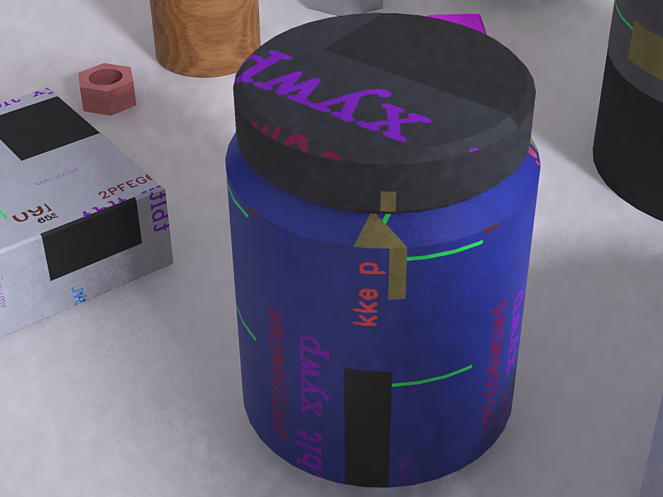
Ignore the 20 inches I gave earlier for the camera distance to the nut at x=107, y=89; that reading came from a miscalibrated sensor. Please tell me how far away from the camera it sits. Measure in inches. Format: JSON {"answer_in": 16.4}
